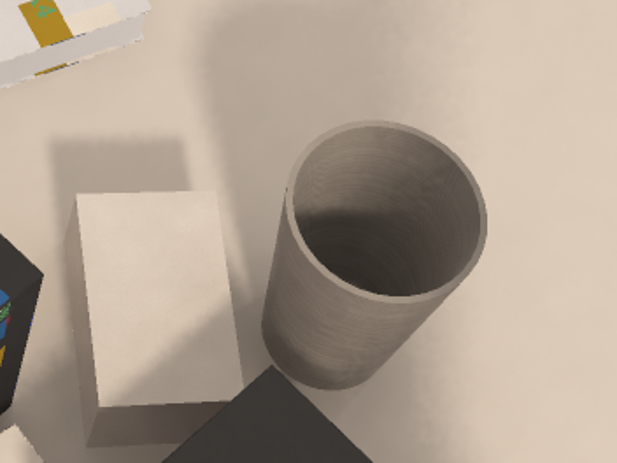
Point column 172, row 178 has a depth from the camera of 102.5 cm.
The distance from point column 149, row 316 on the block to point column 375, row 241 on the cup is 11.3 cm.
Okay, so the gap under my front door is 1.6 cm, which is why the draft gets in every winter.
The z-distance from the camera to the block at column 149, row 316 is 94 cm.
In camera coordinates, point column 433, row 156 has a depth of 93.2 cm.
